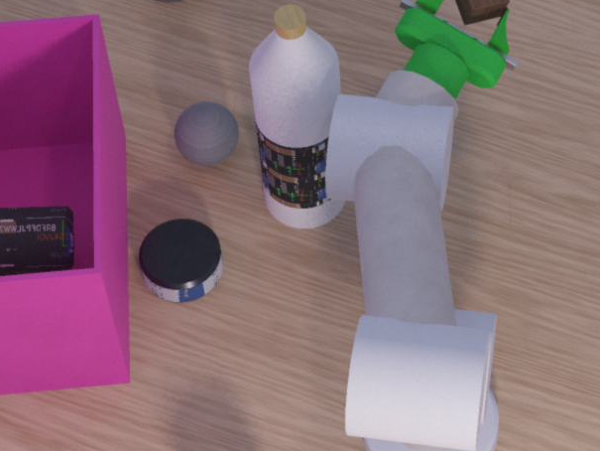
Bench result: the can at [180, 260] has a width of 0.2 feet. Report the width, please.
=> 0.2 feet
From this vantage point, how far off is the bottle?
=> about 4.5 feet
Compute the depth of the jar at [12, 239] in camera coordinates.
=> about 4.6 feet
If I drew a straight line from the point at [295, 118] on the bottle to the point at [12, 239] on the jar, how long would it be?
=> about 0.8 feet
